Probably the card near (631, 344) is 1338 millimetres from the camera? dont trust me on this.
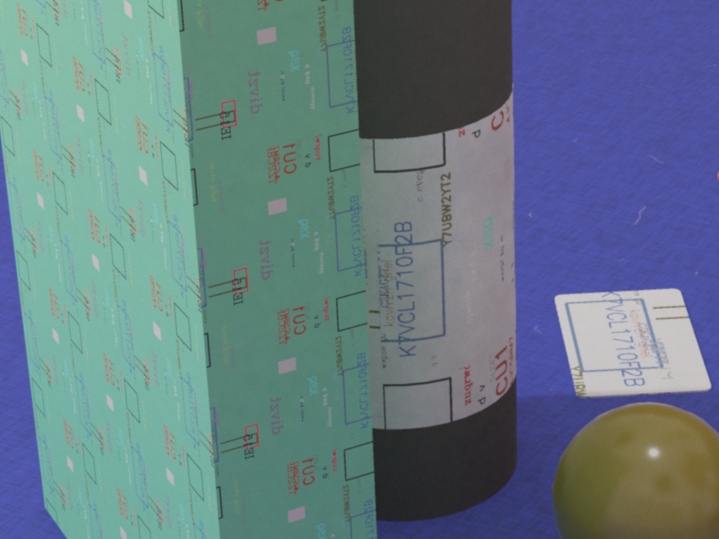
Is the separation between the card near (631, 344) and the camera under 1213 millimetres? yes
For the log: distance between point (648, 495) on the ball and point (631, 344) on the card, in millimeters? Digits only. 201
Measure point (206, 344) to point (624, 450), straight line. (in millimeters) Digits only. 185
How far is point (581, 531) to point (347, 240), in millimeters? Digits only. 173
